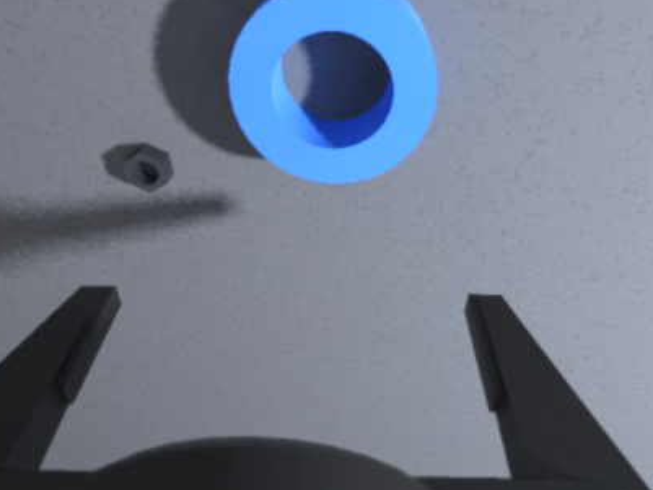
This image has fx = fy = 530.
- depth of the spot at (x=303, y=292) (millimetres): 205
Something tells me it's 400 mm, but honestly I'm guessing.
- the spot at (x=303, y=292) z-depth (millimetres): 205
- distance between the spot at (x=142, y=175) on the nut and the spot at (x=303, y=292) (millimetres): 73
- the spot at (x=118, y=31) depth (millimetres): 149
